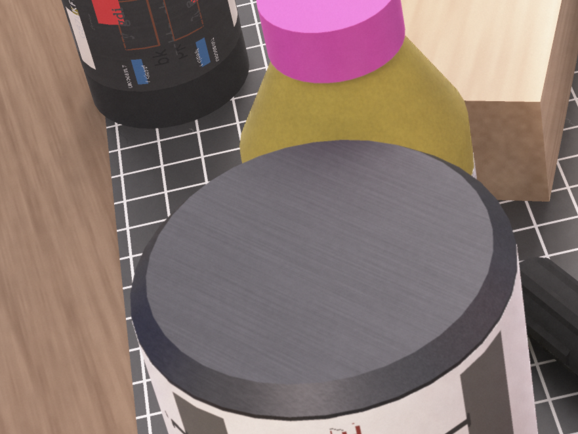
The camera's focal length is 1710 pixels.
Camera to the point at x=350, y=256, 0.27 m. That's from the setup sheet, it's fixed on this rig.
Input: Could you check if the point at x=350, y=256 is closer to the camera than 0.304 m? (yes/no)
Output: Yes
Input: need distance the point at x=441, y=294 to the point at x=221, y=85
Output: 0.205 m
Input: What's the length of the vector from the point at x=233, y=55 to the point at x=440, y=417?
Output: 0.215 m
